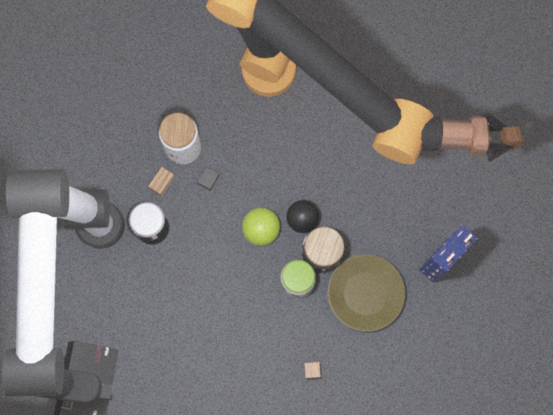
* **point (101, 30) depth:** 2.3 meters
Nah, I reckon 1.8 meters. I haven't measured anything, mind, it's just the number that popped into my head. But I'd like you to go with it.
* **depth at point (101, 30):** 2.3 meters
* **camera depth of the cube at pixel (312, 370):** 2.2 meters
